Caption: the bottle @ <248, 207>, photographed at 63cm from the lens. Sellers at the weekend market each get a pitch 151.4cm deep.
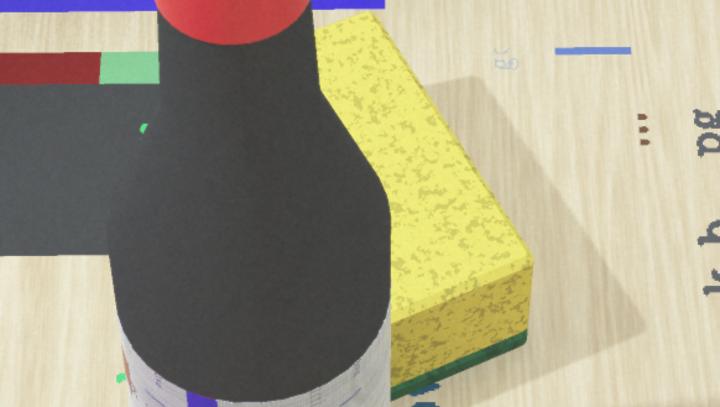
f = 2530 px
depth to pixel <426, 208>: 83.3cm.
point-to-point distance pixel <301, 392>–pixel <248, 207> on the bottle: 7cm.
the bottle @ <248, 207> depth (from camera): 63cm.
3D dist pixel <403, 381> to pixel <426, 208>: 5.8cm.
